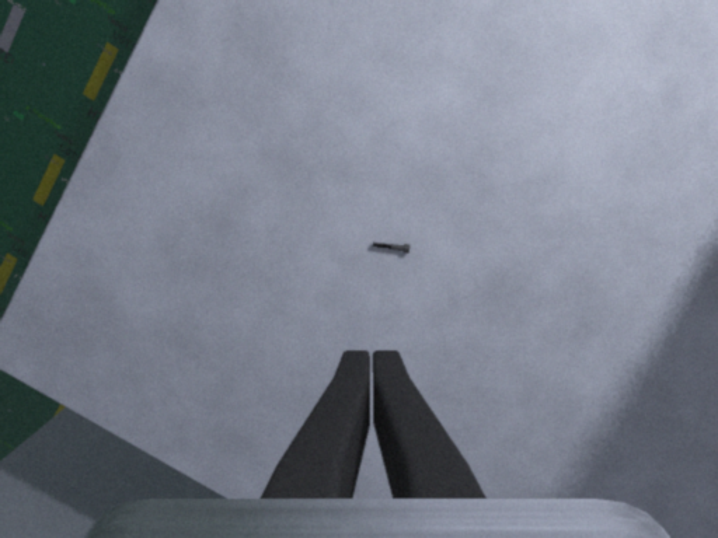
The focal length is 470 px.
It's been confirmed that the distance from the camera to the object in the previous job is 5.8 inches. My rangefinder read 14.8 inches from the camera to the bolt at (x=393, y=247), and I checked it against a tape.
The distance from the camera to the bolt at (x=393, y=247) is 14.8 inches.
